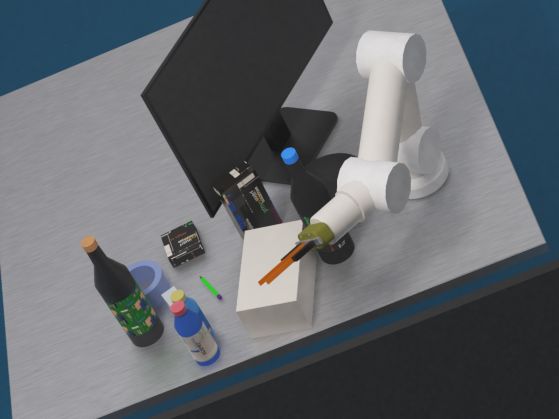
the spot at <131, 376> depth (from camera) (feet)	11.5
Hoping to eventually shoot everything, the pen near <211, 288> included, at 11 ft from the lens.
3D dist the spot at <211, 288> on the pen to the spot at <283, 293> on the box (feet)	0.8
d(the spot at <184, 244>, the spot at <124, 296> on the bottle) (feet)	0.9
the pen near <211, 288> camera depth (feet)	11.8
